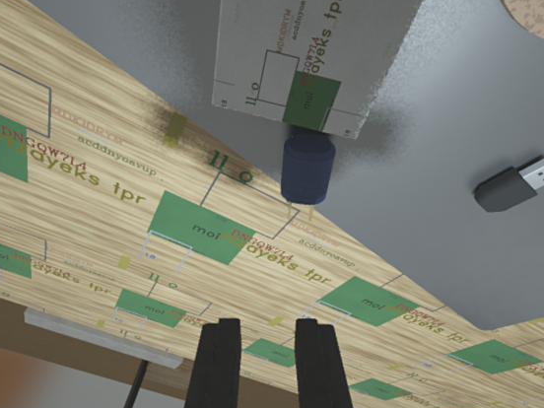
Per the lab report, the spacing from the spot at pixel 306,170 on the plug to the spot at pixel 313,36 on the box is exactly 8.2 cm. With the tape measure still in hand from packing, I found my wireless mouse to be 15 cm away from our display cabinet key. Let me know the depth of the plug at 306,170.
20.2 cm
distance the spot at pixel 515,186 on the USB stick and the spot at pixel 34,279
55.8 cm
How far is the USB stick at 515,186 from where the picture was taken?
21.6 cm
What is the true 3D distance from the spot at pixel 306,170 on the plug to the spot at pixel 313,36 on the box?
8.2 cm
